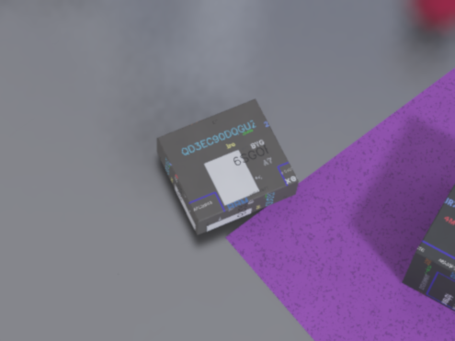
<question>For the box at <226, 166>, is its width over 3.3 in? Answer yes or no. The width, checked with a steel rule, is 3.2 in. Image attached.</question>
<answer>No</answer>
